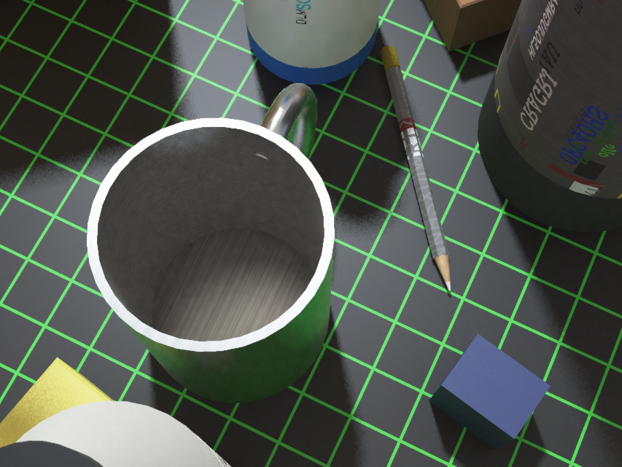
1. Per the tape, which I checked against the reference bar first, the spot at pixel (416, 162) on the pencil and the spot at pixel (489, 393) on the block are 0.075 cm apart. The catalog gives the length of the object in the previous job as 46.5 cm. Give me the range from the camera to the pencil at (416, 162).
Approximately 38.6 cm.
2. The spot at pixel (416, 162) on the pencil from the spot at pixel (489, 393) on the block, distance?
That 0.075 cm doesn't fit this picture. I'd estimate 10.9 cm.
